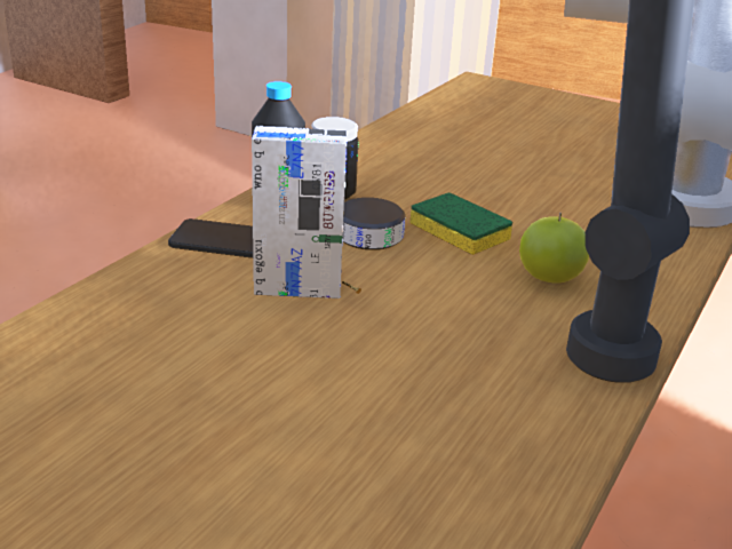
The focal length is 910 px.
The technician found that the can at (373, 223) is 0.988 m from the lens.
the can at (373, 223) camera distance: 0.988 m
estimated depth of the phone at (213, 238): 0.992 m
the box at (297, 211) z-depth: 0.861 m
